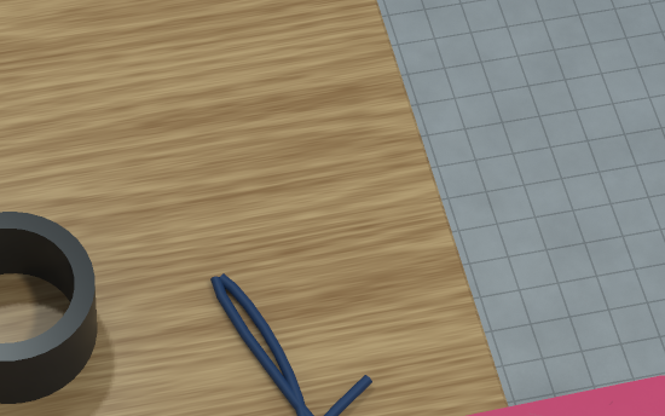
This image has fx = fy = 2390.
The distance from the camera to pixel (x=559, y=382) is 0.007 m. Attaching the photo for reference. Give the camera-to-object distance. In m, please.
About 2.22 m, going by the photo. Is 0.007 m a typo?
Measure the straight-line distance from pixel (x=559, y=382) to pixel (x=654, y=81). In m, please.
about 0.37 m
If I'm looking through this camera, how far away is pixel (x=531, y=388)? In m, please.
about 2.21 m
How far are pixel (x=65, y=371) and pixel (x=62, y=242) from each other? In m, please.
about 0.07 m
